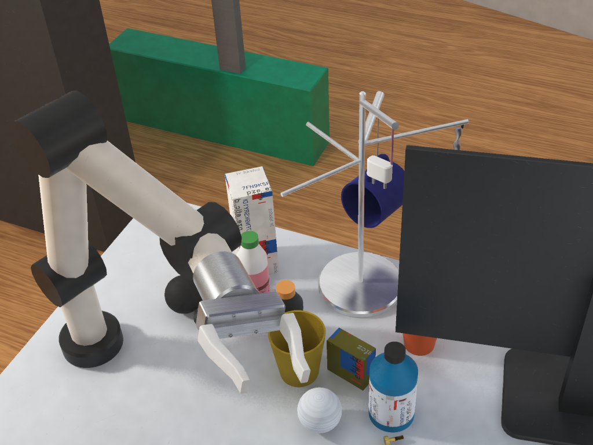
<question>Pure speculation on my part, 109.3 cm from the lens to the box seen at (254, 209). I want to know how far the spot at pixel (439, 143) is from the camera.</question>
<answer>330.3 cm</answer>
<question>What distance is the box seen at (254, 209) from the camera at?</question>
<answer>138.8 cm</answer>
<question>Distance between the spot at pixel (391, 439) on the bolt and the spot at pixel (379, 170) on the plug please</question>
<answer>40.5 cm</answer>
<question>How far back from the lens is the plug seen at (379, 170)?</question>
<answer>112.7 cm</answer>
